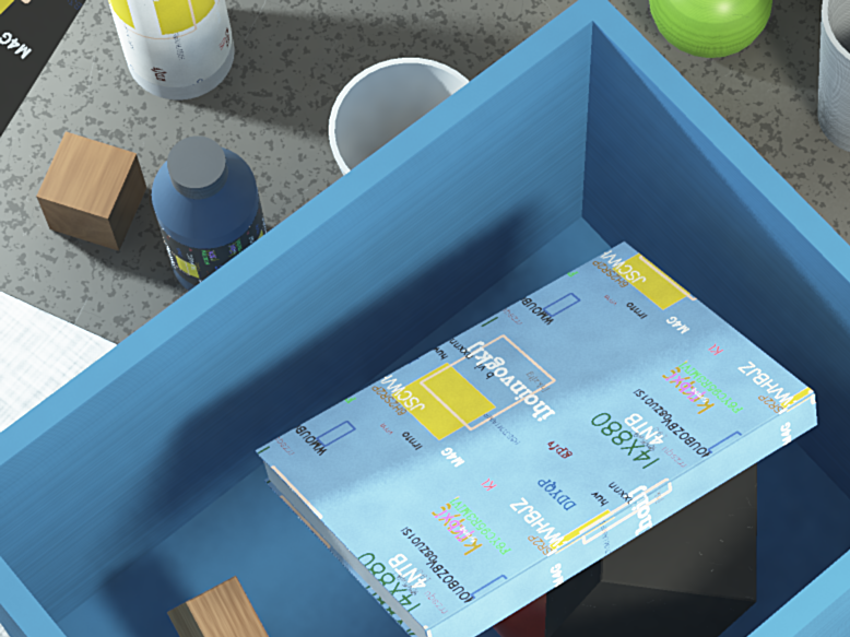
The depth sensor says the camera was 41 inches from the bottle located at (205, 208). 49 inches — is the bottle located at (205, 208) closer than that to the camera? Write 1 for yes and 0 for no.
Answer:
1
